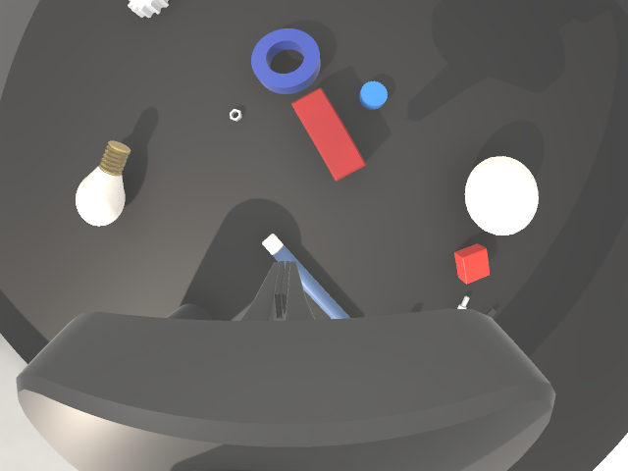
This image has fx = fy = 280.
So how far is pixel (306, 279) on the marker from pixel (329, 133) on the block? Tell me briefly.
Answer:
I'd say 12.3 centimetres.
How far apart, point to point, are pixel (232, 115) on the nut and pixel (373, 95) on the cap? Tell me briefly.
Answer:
They're about 12.3 centimetres apart.
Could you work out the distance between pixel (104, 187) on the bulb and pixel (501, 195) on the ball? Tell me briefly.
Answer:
Around 33.2 centimetres, point to point.
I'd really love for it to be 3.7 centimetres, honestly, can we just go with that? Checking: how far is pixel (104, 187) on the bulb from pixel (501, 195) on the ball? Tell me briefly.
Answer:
33.2 centimetres or so.
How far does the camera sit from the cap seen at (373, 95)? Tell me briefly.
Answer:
About 20.9 centimetres from the camera.
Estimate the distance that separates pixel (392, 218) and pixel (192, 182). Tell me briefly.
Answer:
I get 18.7 centimetres.
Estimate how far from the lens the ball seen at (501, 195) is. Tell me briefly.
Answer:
The ball seen at (501, 195) sits about 17.4 centimetres away.
